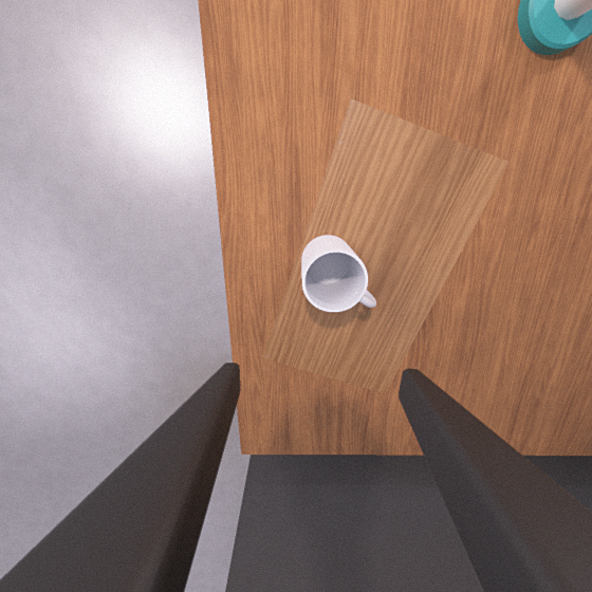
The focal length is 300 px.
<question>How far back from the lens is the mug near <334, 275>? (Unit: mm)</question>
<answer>440 millimetres.</answer>
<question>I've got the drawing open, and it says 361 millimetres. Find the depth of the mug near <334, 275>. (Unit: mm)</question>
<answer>361 millimetres.</answer>
